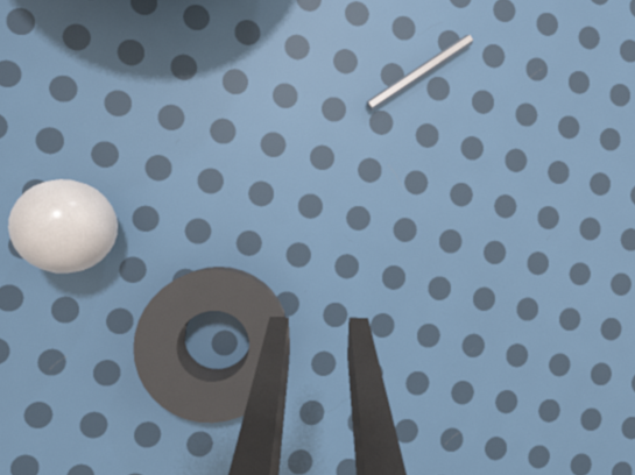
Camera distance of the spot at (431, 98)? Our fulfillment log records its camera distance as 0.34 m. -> 0.34 m
